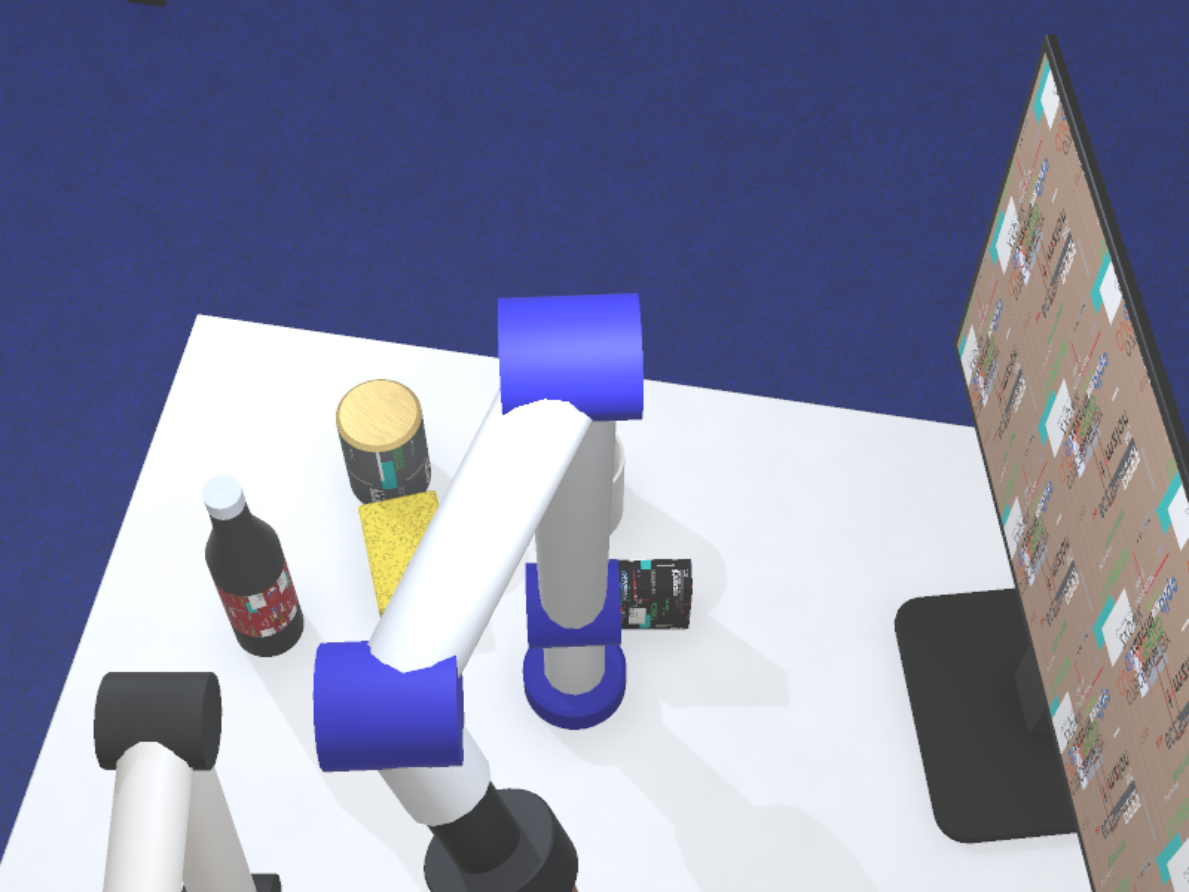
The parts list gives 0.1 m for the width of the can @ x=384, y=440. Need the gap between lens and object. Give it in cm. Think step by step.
Actual size = 10.0 cm (given)
Edge pixels: (342, 447), (424, 431)
Size in pixels = √((424 − 342)² + (447 − 431)²) = 84 px
Focal length ≈ 1790 px
Depth = focal length × actual size / size in pixels = 1790 × 10.0 / 84 = 213.1 cm
